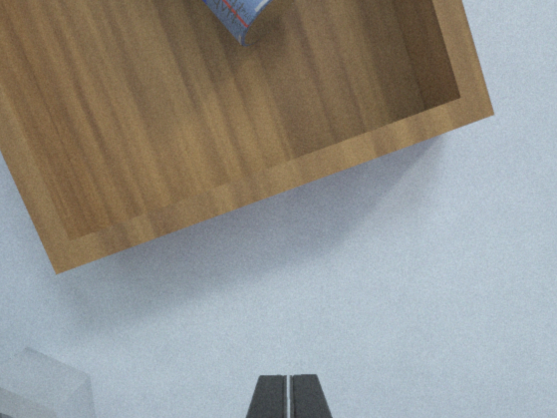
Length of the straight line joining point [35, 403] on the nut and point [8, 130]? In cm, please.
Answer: 7.5cm
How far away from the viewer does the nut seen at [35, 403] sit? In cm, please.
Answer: 11.1cm
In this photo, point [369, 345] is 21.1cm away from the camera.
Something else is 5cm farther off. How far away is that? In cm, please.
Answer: 26.1cm
